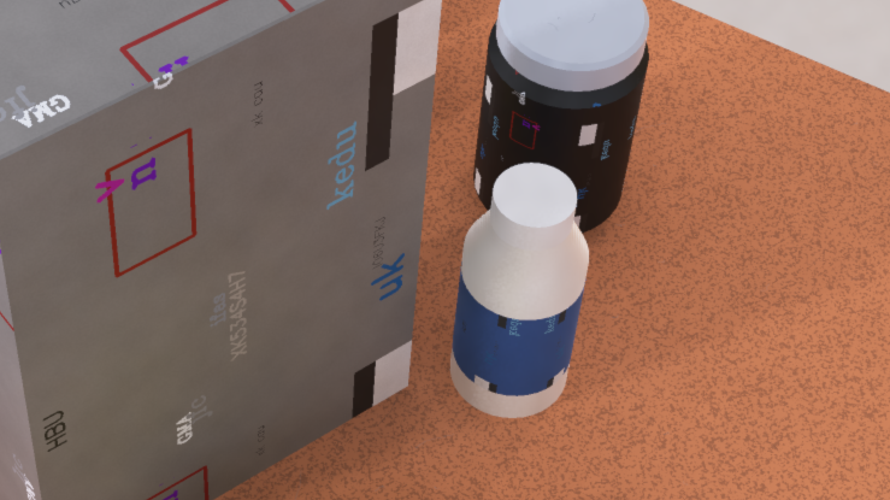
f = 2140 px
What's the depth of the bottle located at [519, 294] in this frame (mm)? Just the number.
771
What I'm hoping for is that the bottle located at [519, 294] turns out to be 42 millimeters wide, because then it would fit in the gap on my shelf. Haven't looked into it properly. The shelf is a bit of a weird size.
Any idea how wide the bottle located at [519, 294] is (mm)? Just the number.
45
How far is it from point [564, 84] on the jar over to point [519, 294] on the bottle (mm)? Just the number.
91
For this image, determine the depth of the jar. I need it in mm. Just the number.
809
